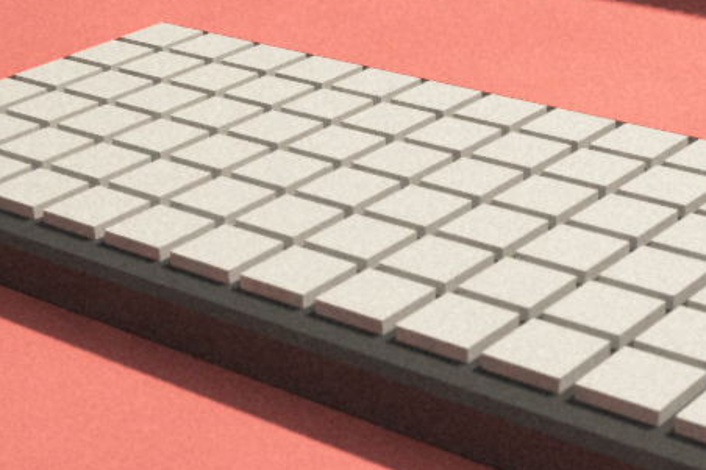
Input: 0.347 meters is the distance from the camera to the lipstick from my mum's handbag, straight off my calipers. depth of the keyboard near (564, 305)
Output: about 0.305 meters
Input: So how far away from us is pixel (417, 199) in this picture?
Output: about 0.353 meters
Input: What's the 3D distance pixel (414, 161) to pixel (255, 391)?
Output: about 0.08 meters
